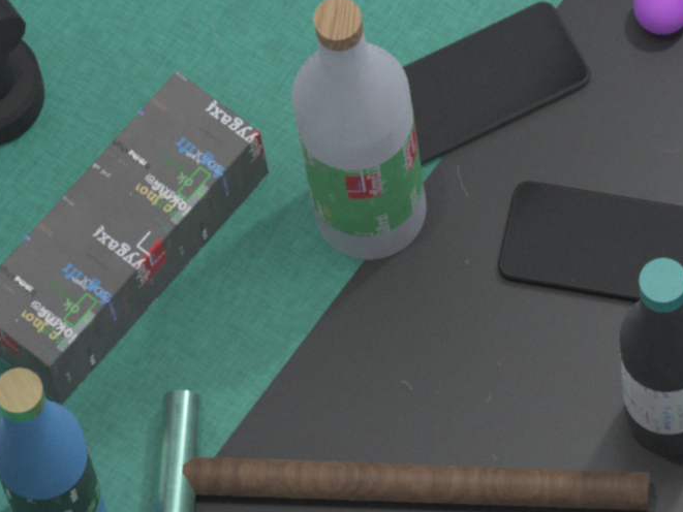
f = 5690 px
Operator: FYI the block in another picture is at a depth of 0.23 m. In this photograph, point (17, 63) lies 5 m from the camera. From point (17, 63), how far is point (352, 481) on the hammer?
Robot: 0.49 m
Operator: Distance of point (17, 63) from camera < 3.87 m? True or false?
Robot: False
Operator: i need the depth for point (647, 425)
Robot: 4.81 m
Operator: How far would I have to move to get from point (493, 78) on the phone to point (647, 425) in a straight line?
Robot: 0.38 m
